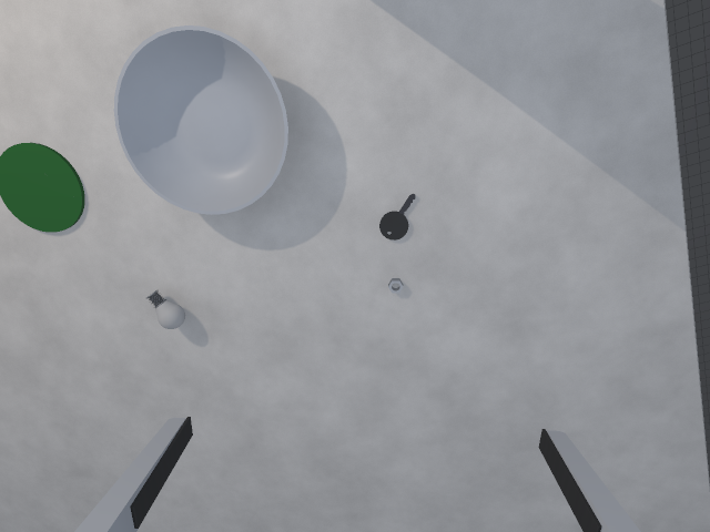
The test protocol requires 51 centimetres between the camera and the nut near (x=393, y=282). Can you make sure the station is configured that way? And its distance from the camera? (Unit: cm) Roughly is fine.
40
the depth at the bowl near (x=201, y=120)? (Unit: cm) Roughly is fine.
36
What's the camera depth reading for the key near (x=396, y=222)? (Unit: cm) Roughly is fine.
38
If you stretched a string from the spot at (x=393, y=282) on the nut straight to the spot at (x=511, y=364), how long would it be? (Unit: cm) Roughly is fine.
15
